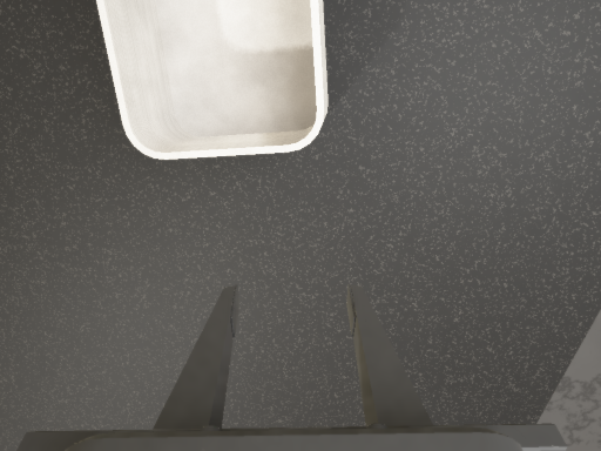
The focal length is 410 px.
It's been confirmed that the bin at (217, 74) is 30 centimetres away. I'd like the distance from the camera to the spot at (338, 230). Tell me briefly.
That's 33.5 centimetres.
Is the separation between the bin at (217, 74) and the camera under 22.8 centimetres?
No
